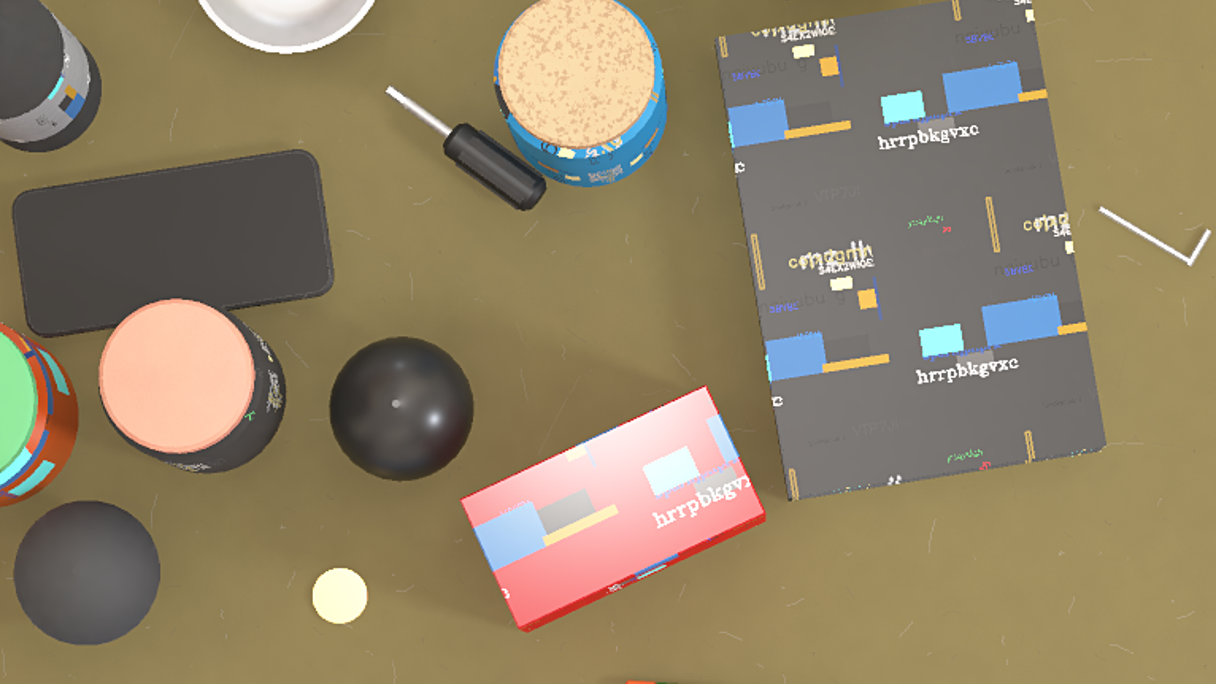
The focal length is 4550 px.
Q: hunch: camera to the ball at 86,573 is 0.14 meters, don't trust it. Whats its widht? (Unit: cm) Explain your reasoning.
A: Depth ≈ 207.3 cm
Edge pixels: (15, 572), (159, 572)
Span in the image = 159 - 15 = 144 px
Real span = depth · span in the image / focal length = 207.3 · 144 / 4550 = 6.6 cm
